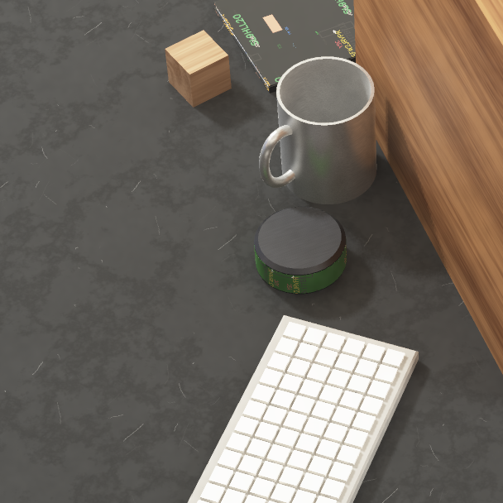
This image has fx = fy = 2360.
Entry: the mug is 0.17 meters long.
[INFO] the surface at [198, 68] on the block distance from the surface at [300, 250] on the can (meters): 0.31
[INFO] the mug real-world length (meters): 0.17
